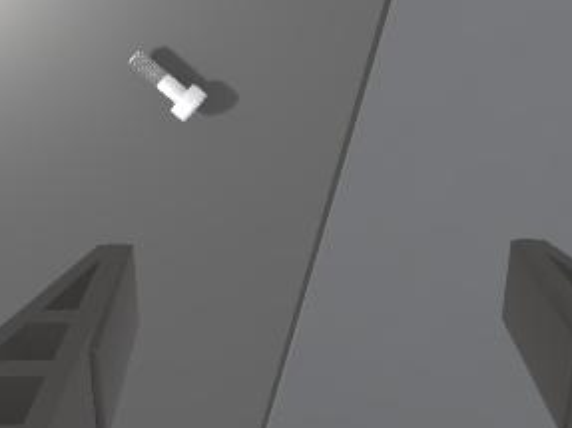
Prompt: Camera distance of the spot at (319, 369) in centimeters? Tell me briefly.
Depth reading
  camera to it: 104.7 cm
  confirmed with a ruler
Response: Seen from the camera, the spot at (319, 369) lies at a depth of 104.7 cm.

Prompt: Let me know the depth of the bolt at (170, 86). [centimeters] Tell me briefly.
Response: The bolt at (170, 86) has a depth from the camera of 22.9 cm.

